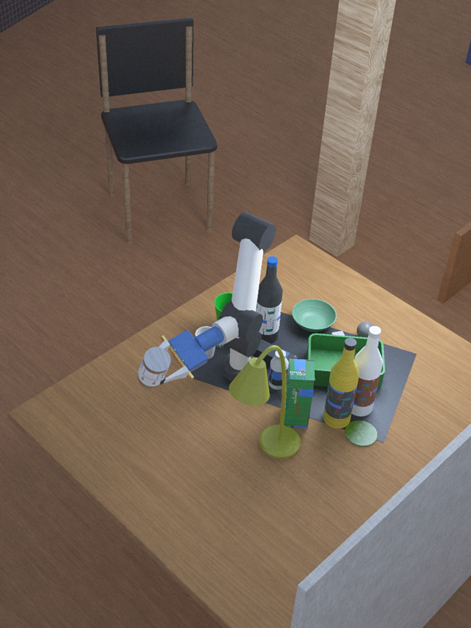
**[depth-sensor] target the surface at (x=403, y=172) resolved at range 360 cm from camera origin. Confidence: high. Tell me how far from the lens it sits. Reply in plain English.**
I'll go with the given 360 cm.

